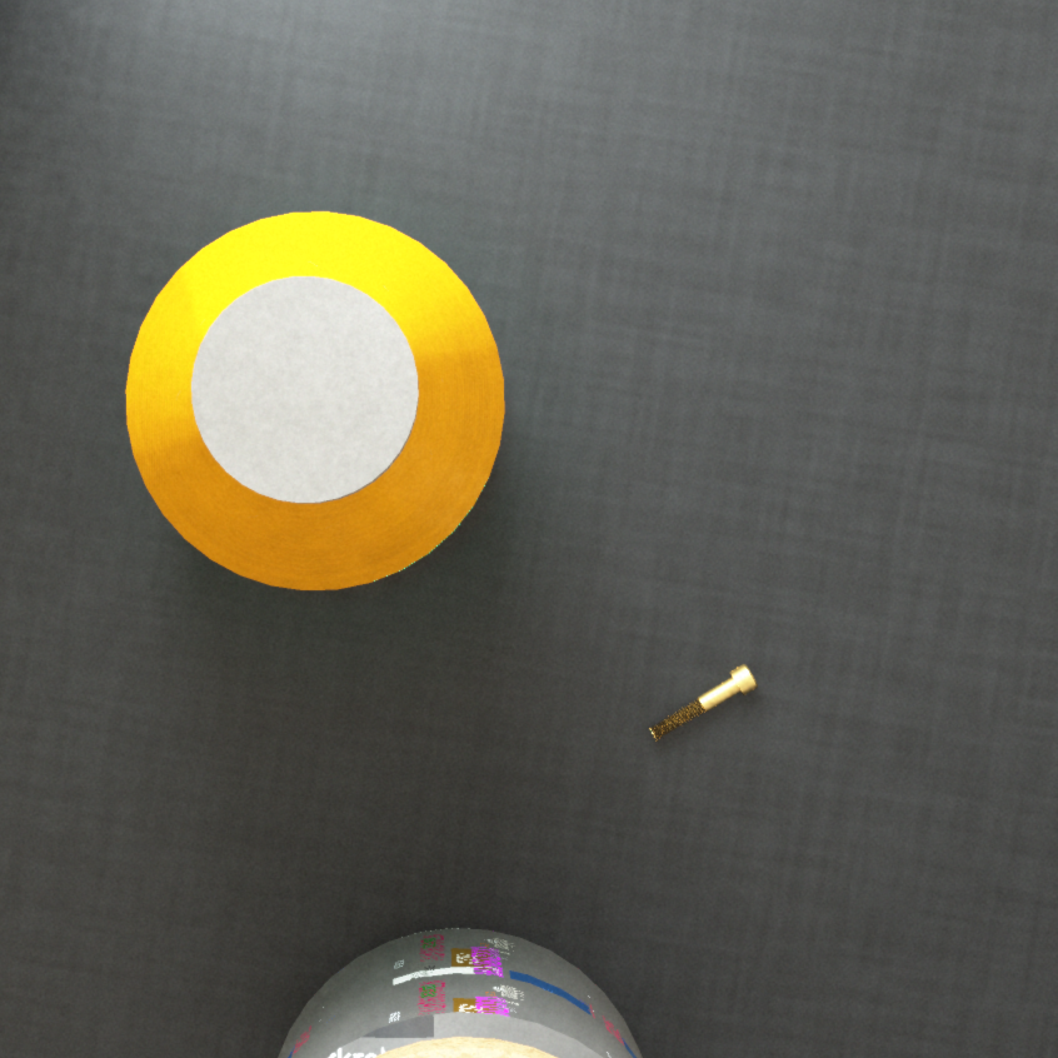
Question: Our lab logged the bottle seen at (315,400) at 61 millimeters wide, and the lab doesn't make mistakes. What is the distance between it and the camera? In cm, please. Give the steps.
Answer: Real span = 6.1 cm (given)
Edges: (137, 341), (493, 460)
Span in pixels = sqrt((493 - 137)^2 + (460 - 341)^2) = 375 px
Focal length: about 3970 px
Depth = focal length * real span / span in pixels = 3970 * 6.1 / 375 = 64.6 cm
